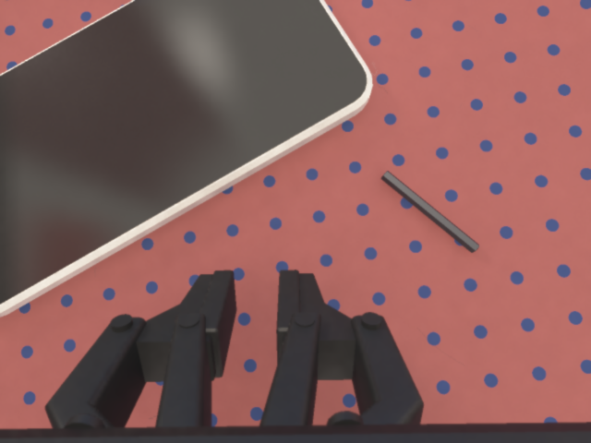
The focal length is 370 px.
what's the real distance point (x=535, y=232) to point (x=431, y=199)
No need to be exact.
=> Around 3 centimeters.
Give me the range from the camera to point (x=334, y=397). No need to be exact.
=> Around 12 centimeters.
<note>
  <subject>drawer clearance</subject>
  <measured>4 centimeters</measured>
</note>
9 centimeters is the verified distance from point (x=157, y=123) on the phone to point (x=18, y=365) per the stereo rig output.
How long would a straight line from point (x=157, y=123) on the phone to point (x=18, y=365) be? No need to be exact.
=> 9 centimeters.
